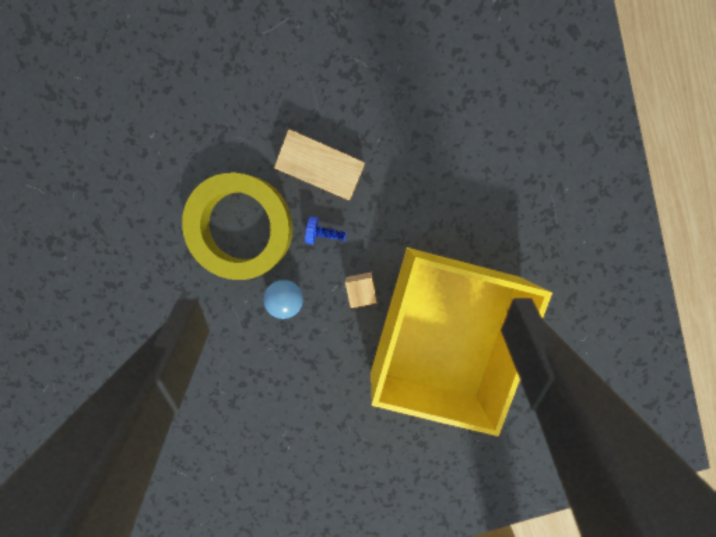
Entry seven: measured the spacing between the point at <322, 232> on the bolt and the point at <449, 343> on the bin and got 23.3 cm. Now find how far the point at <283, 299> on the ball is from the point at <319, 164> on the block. Going straight from the point at <319, 164> on the block to the point at <283, 299> on the ball covers 17.2 cm.
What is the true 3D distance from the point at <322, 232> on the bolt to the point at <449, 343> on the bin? Straight-line distance, the point at <322, 232> on the bolt to the point at <449, 343> on the bin: 23.3 cm.
